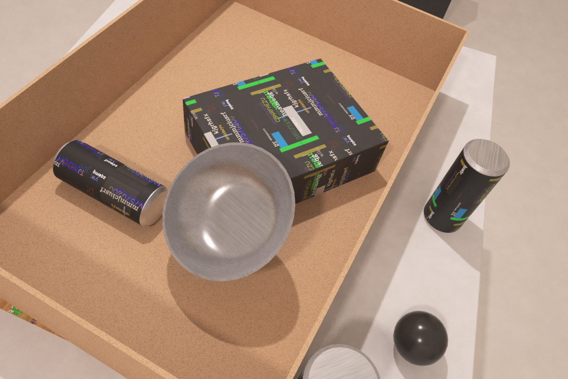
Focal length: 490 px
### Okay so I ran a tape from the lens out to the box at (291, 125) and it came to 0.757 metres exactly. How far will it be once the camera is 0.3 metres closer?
It works out to 0.457 metres.

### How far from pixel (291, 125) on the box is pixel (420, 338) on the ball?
0.357 metres

